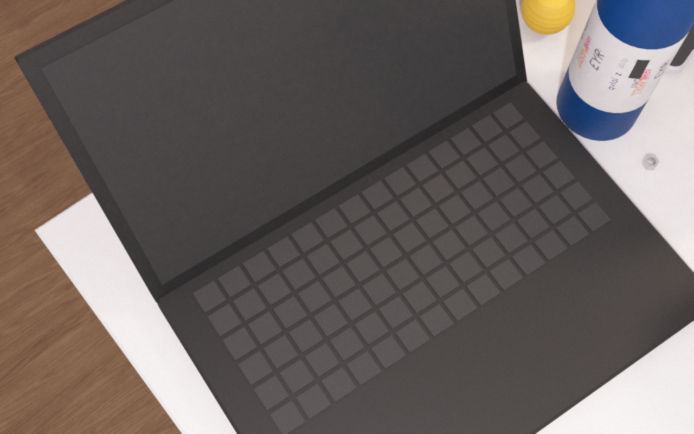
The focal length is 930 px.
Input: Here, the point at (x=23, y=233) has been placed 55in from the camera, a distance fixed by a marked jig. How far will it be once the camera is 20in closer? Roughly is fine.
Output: 35in
